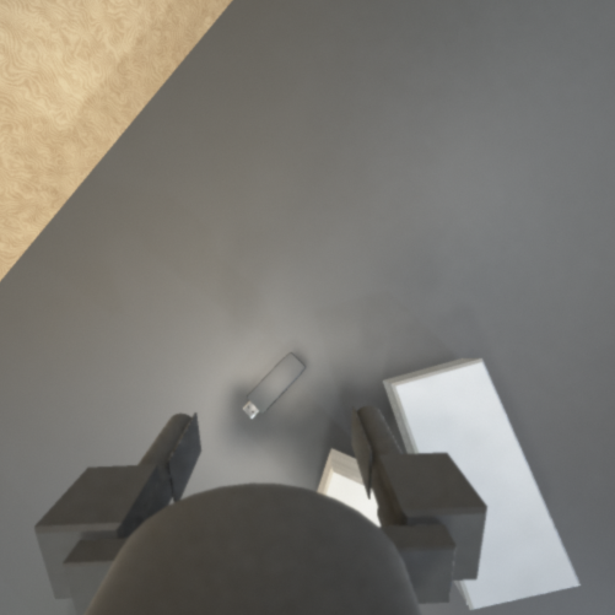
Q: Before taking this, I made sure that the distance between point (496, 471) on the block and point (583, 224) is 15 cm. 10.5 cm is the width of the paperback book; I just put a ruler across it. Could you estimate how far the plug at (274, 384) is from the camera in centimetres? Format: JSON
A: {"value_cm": 15.3}
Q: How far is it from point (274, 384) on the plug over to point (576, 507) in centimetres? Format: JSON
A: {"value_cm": 15.9}
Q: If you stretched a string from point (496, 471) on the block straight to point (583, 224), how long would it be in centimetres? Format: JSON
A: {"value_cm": 15}
